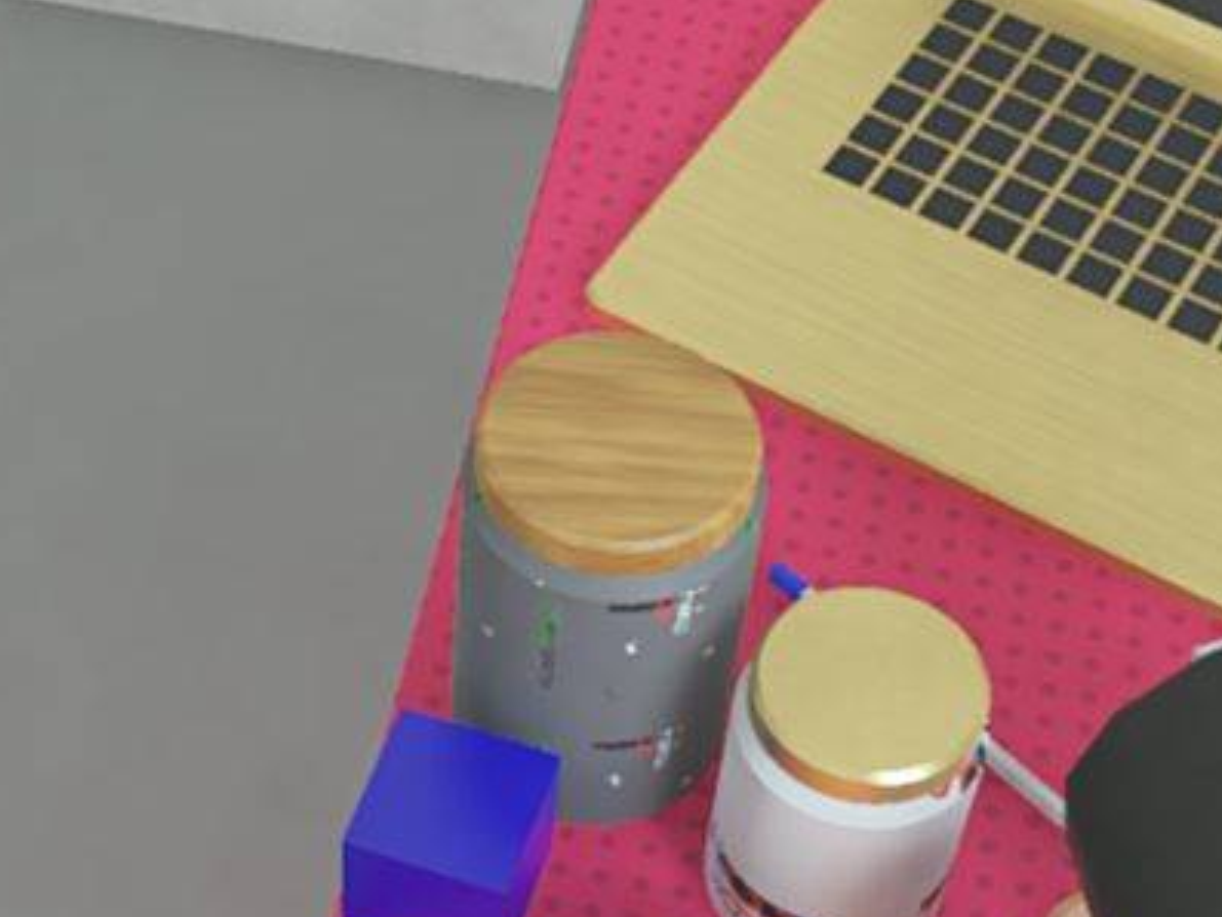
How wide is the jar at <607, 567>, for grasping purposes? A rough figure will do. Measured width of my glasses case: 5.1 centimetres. 8 centimetres
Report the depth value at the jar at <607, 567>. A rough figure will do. 78 centimetres
